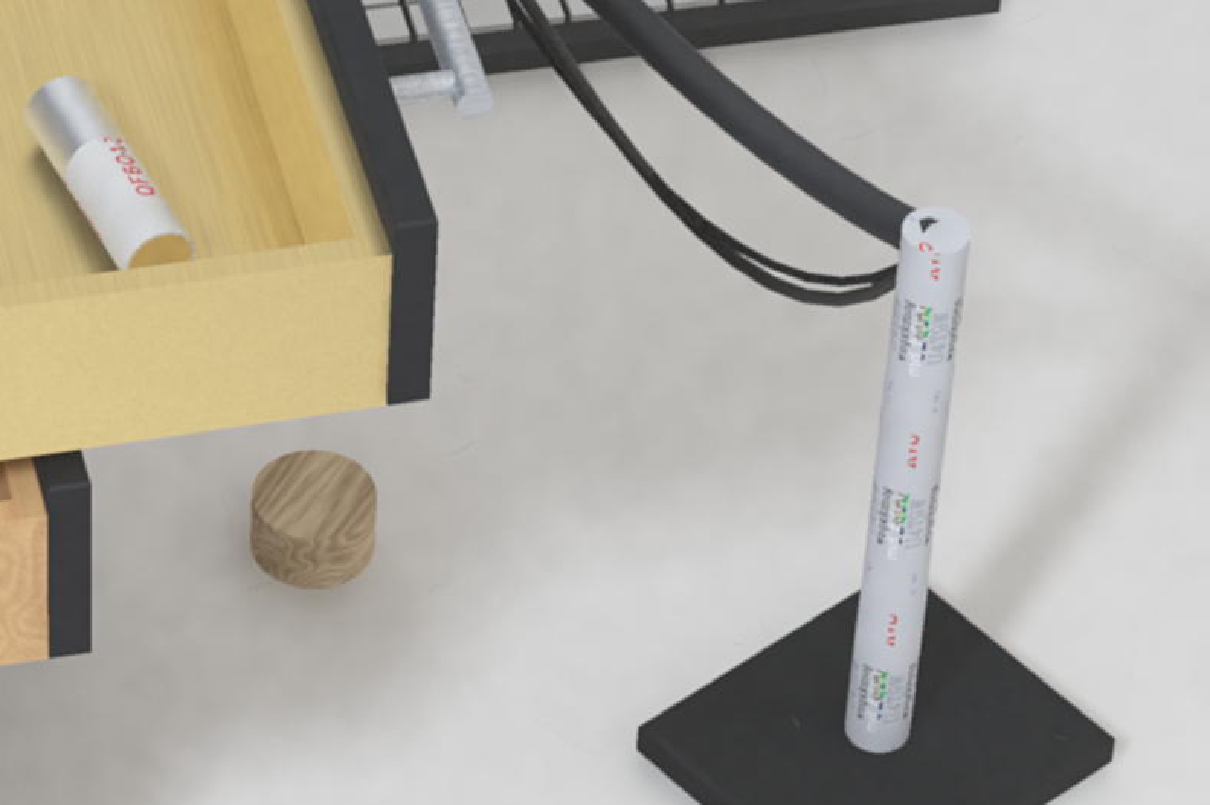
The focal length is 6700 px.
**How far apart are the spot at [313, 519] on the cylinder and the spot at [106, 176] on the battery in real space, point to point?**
Roughly 0.39 m

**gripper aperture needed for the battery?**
Roughly 0.02 m

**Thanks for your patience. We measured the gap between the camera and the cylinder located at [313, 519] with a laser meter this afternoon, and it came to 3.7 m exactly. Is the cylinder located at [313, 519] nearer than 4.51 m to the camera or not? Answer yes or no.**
Yes

